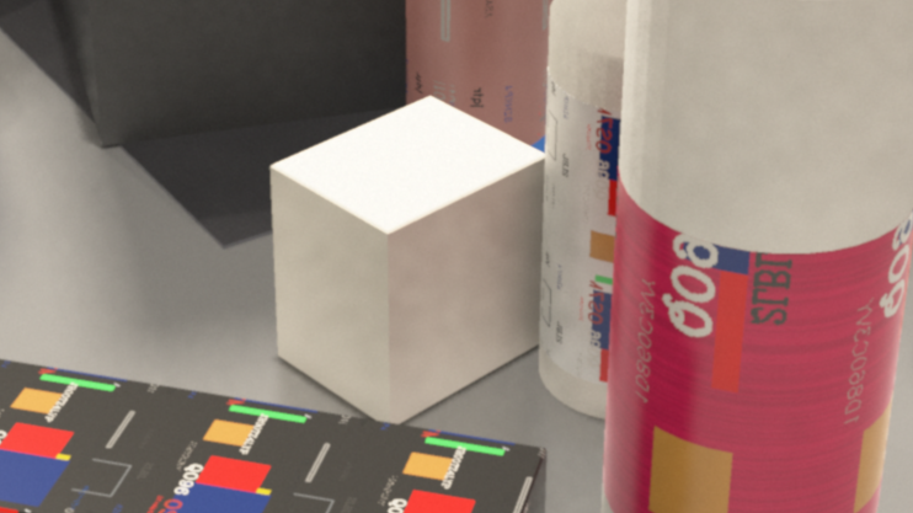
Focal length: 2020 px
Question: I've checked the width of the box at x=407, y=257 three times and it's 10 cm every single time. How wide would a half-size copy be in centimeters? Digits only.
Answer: 5

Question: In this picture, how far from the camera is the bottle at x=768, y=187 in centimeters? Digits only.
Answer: 55

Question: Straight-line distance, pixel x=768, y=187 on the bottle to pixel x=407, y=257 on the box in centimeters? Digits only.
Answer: 20

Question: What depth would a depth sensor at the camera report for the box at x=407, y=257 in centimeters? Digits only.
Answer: 71

